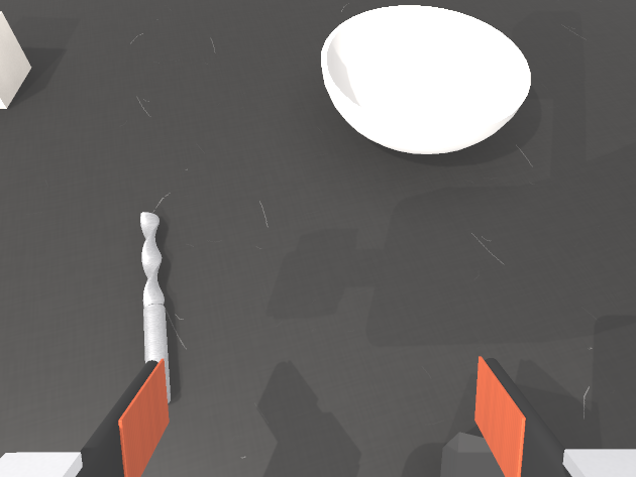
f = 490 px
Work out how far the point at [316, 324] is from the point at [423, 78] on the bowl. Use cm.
Estimated: 18 centimeters.
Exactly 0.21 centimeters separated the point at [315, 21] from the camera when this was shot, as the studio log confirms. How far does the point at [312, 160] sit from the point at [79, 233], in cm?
roughly 12.6 centimeters
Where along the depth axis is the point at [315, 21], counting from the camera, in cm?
I think there's been a mix-up: it looks like 35 centimeters, not 0.21 centimeters.
